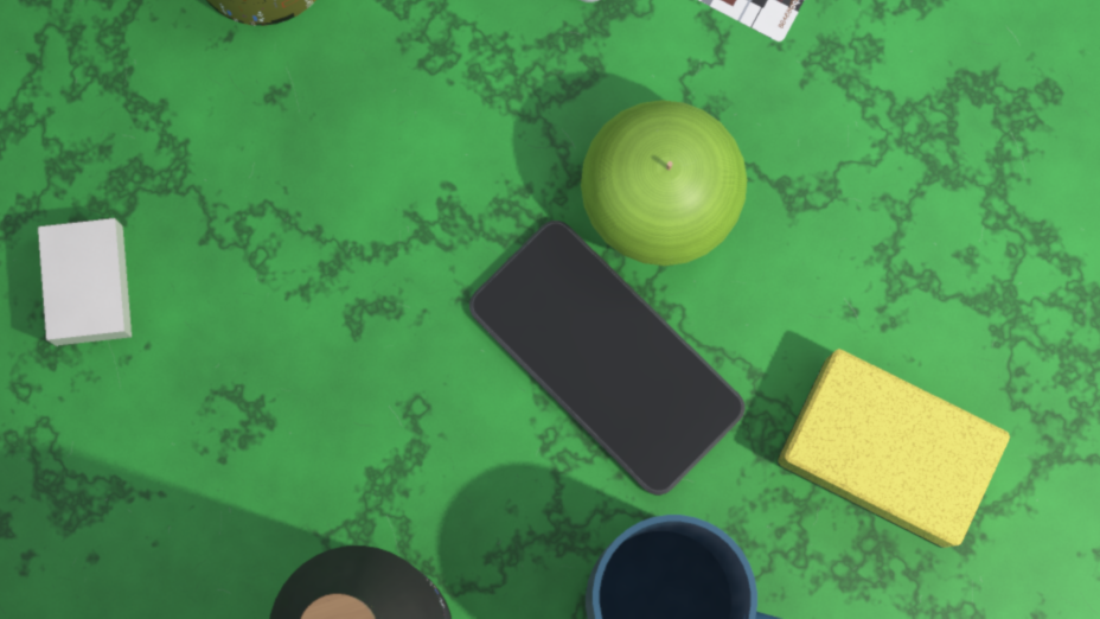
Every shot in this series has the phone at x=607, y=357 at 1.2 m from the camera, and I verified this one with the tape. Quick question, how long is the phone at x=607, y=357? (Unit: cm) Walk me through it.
Distance = 120.0 cm (given)
Opposite edges: (508, 258), (704, 454)
Size in the image = √((704 - 508)² + (454 - 258)²) = 277 px
Focal length ≈ 2380 px
Real size = distance × size in the image / focal length = 120.0 × 277 / 2380 = 14.0 cm
